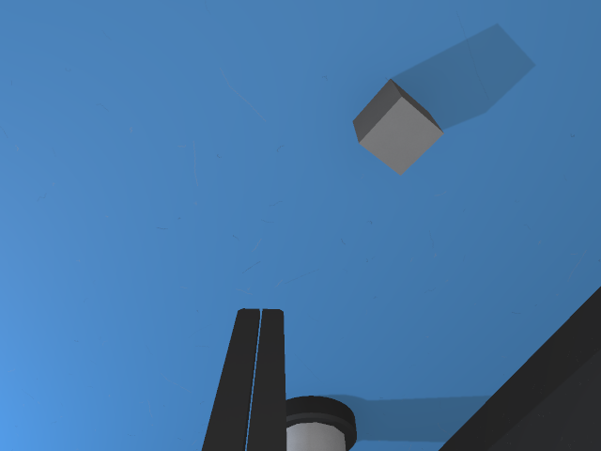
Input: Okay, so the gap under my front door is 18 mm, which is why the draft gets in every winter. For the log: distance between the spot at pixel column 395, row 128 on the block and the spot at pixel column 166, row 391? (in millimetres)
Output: about 323 mm
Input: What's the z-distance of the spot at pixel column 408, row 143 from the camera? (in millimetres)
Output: about 213 mm
